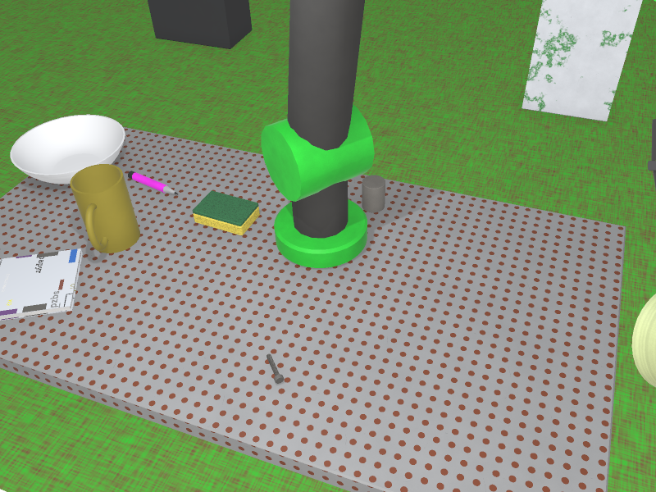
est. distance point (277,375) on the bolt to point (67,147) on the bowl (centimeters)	65.7
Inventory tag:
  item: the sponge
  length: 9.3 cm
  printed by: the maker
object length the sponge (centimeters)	9.3
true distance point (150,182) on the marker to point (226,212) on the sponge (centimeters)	17.4
